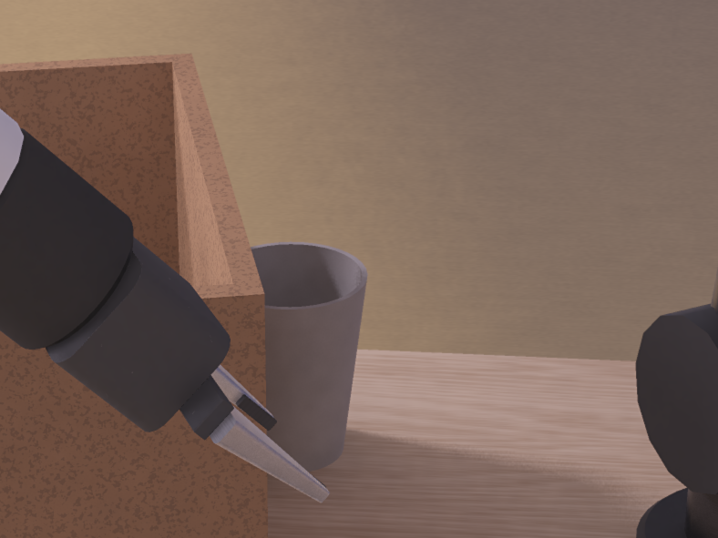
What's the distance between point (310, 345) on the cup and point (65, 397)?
about 0.26 m
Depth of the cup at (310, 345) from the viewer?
about 1.13 m
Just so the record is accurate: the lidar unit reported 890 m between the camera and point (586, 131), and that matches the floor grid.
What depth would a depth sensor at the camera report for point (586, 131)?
That 890 m doesn't fit this picture. I'd estimate 3.418 m.
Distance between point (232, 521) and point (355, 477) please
about 0.246 m
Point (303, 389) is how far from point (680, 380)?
about 0.233 m
